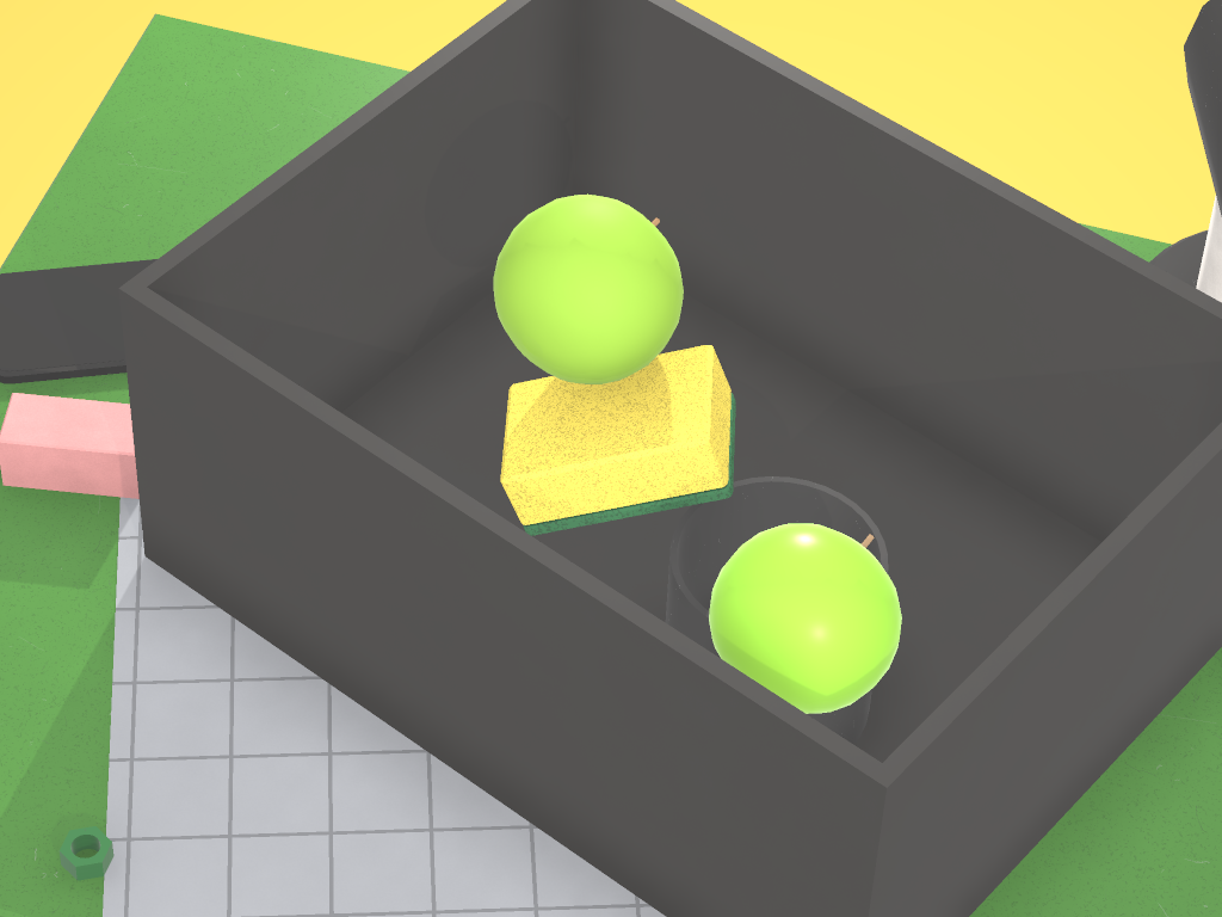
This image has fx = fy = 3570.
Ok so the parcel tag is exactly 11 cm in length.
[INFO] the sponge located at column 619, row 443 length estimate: 10 cm.
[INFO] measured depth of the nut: 150 cm.
